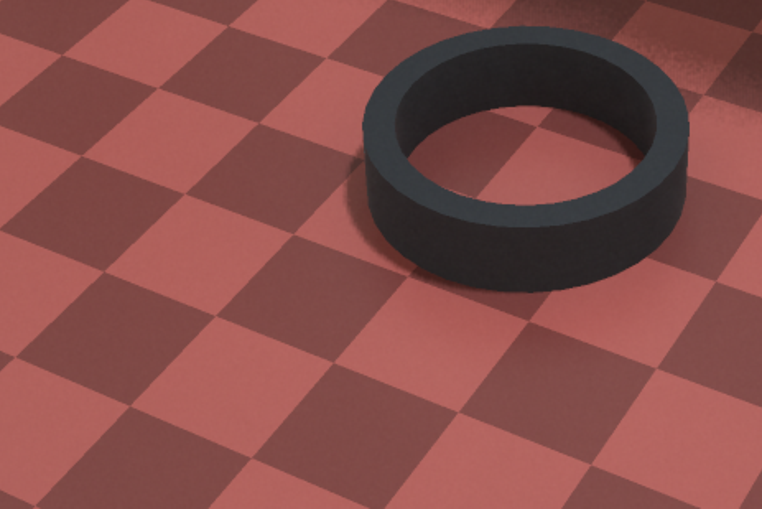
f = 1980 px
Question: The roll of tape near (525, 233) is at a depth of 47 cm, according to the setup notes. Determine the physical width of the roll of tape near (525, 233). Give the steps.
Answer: Distance ≈ 47.0 cm (your figure)
Edge pixels: (366, 159), (687, 159)
Size in pixels = 687 − 366 = 321 px
Real size = distance × size in pixels / focal length = 47.0 × 321 / 1980 = 7.6 cm
